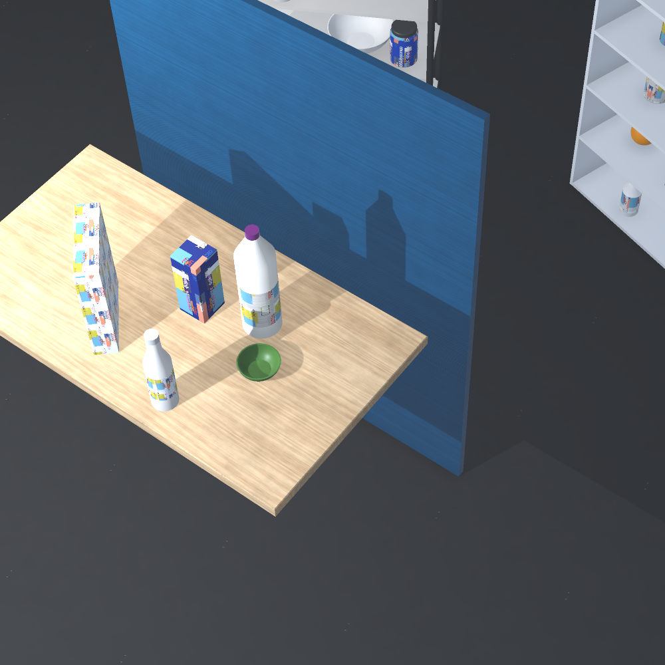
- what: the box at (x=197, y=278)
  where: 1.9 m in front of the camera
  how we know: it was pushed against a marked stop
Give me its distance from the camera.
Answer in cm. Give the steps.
Depth: about 190.0 cm (from the question)
So the depth is 190.0 cm.
